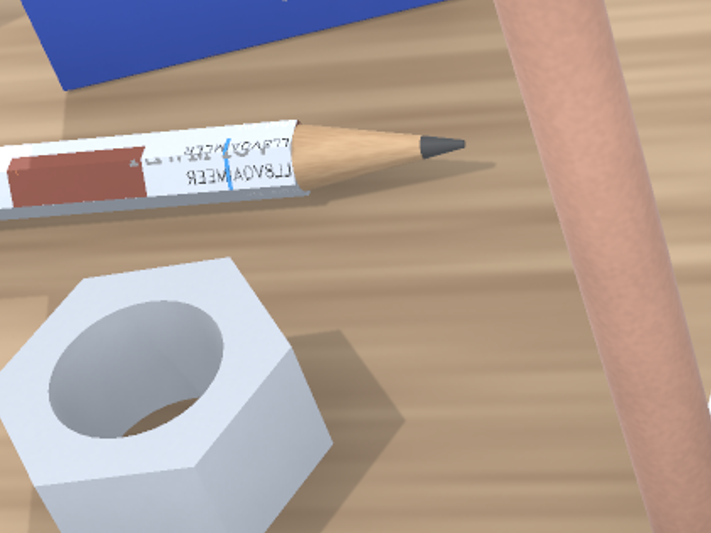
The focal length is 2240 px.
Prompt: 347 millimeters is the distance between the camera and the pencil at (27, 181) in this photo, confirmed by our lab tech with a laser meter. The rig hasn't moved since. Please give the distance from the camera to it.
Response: 347 millimeters.

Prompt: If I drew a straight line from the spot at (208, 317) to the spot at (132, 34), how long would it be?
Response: About 84 millimeters.

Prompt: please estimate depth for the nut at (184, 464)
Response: About 279 millimeters.

